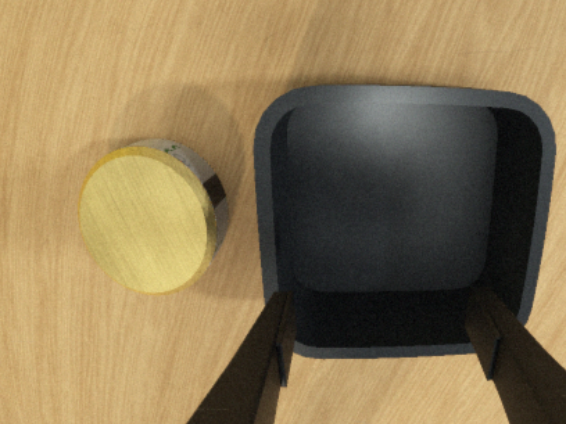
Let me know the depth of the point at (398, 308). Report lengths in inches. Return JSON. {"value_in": 9.1}
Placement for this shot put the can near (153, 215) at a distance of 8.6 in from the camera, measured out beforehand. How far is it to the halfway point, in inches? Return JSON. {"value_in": 4.3}
